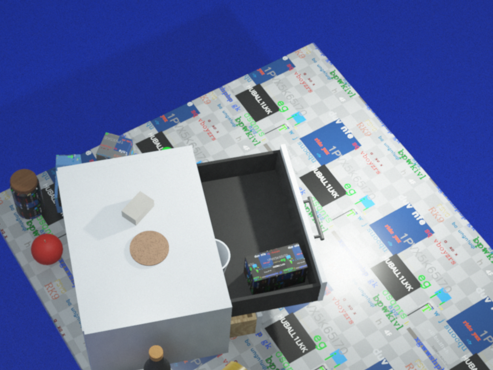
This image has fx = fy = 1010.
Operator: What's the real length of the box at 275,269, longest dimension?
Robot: approximately 14 cm
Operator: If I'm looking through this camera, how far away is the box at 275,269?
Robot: approximately 227 cm
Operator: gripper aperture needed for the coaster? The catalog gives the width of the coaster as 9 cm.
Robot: 9 cm
